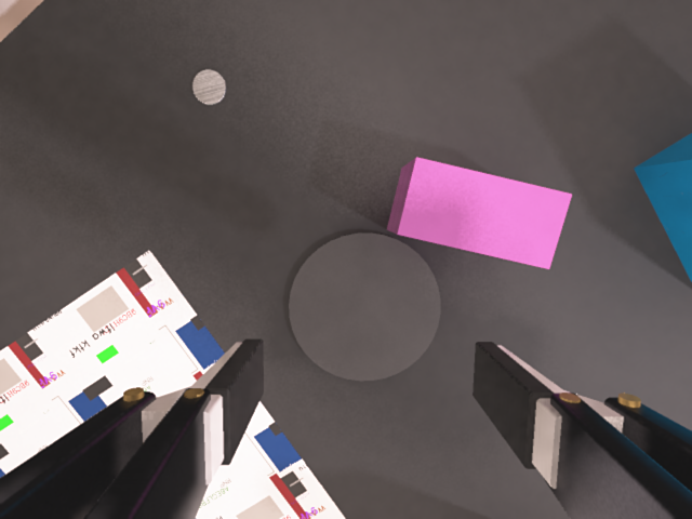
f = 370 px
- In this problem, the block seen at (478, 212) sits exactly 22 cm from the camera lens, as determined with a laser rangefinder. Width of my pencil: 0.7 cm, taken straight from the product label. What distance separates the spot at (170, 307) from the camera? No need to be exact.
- Roughly 28 cm
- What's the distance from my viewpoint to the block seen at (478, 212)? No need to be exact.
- 22 cm
